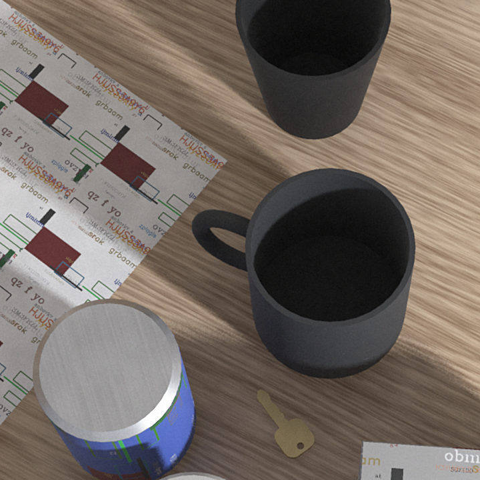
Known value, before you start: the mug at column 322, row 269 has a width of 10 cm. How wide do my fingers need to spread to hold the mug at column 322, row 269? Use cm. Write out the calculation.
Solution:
True size = 10.0 cm (your figure)
No estimate is needed, so the answer is 10.0 cm.
